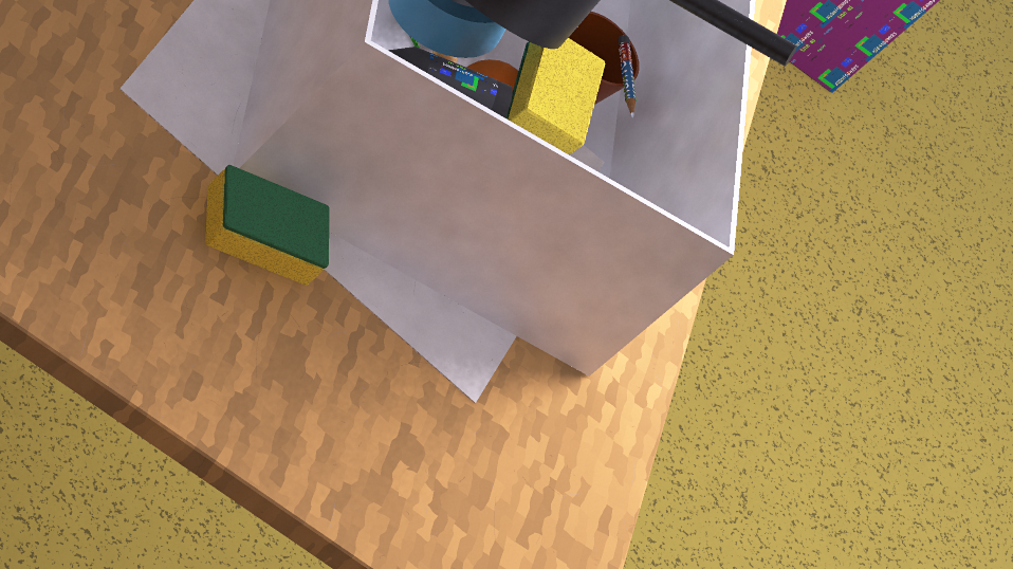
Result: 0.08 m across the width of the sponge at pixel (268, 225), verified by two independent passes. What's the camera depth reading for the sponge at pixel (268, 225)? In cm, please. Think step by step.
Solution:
True size = 8.0 cm (given)
Endpoints: (252, 263), (283, 187)
Size in the image = √((283 − 252)² + (263 − 187)²) = 82 px
Focal length ≈ 3640 px
Distance from the camera = focal length × true size / size in the image = 3640 × 8.0 / 82 = 355.1 cm
